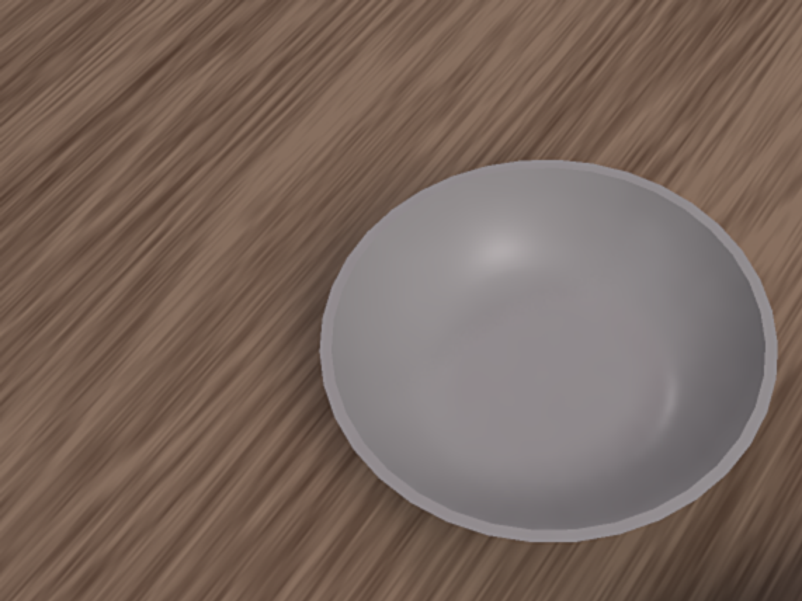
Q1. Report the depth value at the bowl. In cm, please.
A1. about 32.9 cm

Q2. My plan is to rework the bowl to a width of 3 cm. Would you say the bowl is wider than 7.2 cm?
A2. yes

